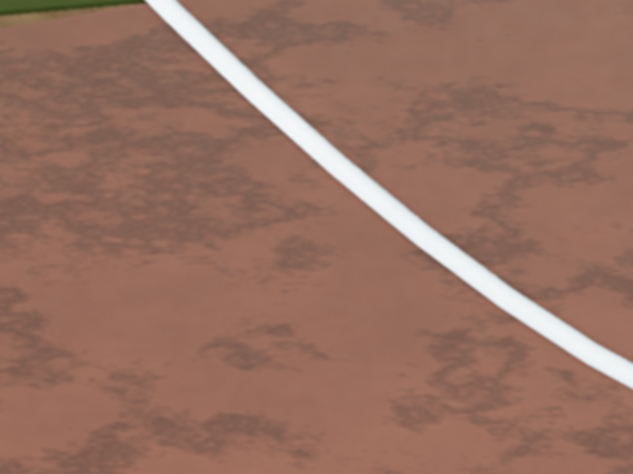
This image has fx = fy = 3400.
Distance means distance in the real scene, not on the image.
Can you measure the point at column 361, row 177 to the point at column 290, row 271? approximately 54 cm
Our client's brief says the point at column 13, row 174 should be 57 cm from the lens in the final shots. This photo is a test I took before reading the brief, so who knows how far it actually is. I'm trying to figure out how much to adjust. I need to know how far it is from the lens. approximately 117 cm
